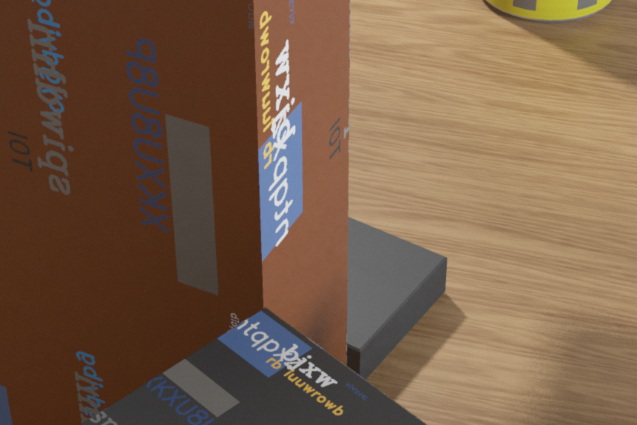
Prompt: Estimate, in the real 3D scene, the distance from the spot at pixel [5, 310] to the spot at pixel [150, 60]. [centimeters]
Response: 12.8 centimetres

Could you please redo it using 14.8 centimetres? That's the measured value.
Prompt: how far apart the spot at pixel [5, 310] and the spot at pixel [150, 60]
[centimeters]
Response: 14.8 centimetres

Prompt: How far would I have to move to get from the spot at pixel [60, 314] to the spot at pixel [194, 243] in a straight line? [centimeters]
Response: 7.9 centimetres

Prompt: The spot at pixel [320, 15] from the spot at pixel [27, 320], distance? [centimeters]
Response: 17 centimetres

